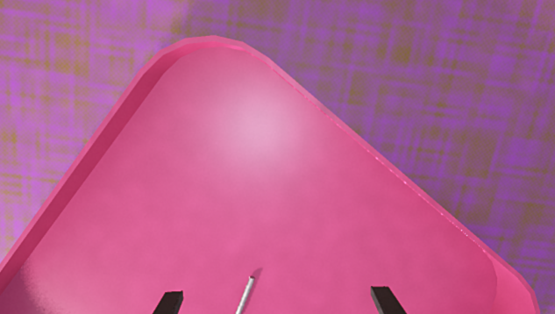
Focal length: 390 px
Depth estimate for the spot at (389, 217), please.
229 mm
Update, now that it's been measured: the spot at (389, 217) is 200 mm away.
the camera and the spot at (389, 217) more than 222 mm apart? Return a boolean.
false
